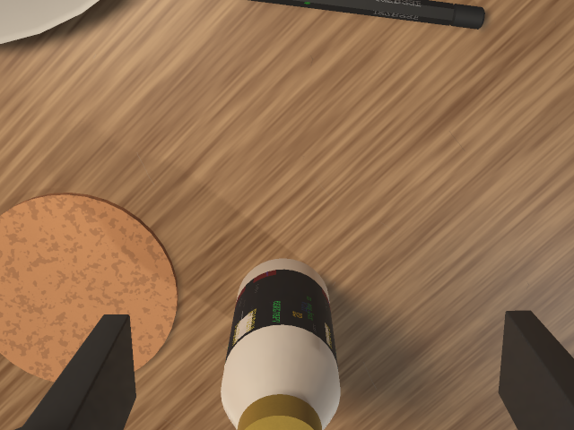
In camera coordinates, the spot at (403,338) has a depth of 36.1 centimetres.
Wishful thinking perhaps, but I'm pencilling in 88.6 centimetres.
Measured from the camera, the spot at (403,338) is 36.1 centimetres away.
